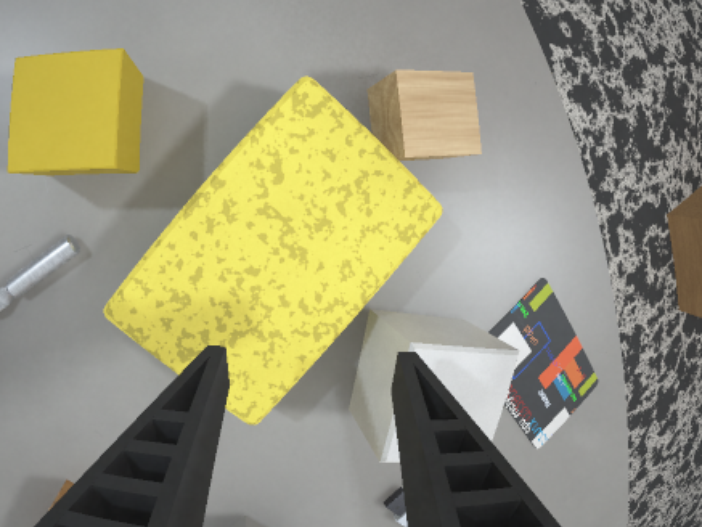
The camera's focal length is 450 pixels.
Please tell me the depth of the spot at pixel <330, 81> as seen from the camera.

Approximately 16.4 cm.

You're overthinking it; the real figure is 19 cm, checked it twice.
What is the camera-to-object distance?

You said it's 19 cm.

